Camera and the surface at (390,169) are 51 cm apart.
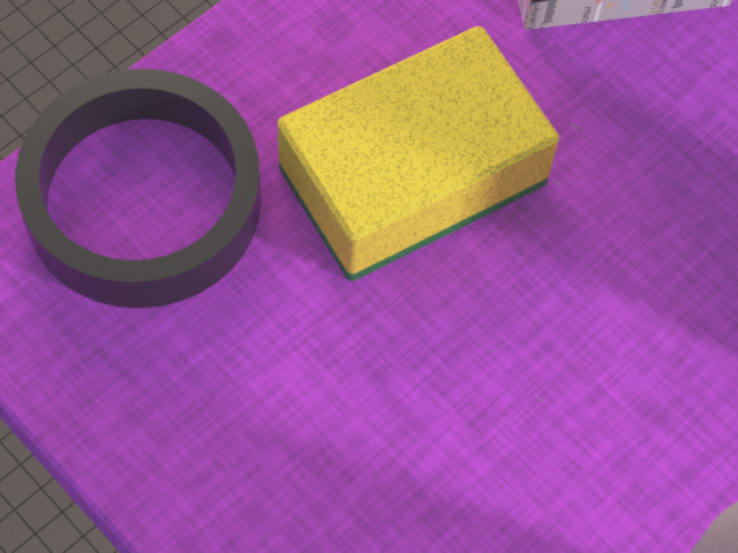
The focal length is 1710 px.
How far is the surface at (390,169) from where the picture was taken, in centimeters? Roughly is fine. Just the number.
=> 51
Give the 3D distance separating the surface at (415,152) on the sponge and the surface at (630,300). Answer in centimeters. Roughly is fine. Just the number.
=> 8
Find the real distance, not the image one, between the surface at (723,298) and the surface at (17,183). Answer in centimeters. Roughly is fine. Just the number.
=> 22
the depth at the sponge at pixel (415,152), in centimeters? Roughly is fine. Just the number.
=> 51
